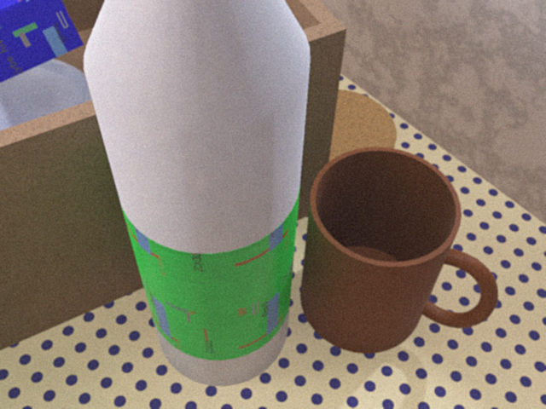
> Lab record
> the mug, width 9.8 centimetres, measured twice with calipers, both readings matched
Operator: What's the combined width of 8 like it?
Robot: 78.4 centimetres
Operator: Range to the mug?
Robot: 43.5 centimetres
